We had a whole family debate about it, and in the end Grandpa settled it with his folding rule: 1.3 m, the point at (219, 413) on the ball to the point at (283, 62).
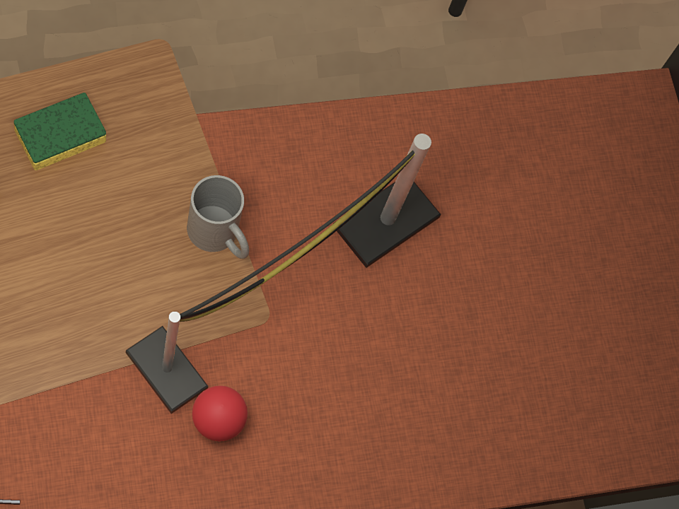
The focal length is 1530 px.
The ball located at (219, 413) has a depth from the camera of 1.9 m.
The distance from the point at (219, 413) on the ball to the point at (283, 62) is 1.3 m.
